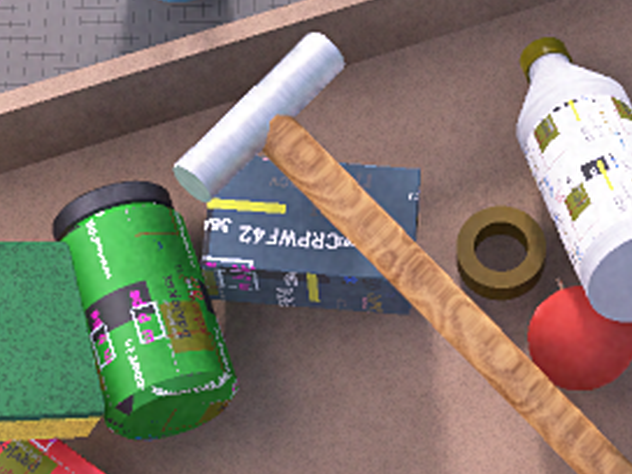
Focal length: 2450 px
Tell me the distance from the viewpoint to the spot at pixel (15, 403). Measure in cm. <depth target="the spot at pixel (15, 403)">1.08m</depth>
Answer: 108 centimeters, as you mentioned.
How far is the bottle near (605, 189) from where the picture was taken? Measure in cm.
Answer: It's 110 centimeters away.
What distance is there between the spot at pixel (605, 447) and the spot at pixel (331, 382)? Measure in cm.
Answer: Straight line: 14 centimeters.
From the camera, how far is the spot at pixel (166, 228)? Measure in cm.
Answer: The depth is 114 centimeters.
